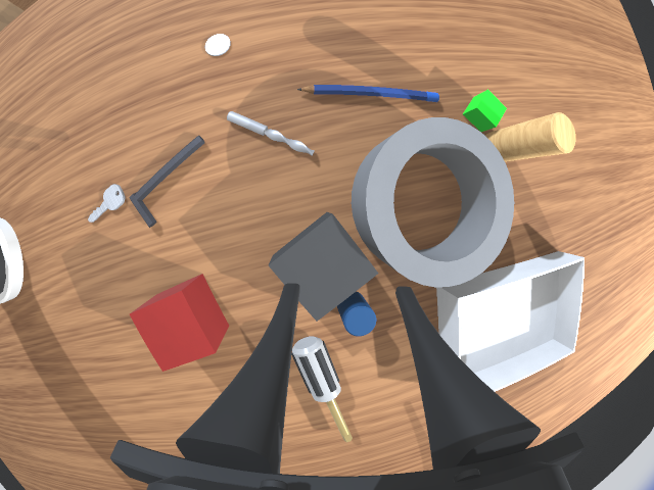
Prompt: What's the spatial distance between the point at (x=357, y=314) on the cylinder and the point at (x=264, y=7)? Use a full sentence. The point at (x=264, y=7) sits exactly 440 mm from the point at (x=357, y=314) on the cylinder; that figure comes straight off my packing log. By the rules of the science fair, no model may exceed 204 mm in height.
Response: Measured in 3D, the distance from the point at (x=357, y=314) on the cylinder to the point at (x=264, y=7) is 440 mm.

